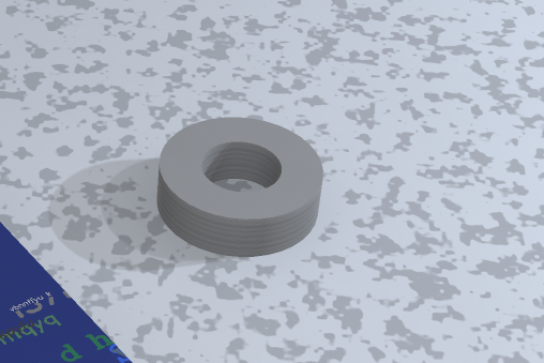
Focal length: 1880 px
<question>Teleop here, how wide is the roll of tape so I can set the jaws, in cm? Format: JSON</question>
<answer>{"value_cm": 6.3}</answer>
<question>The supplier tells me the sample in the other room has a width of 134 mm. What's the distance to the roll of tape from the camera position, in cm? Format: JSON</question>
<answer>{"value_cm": 71.9}</answer>
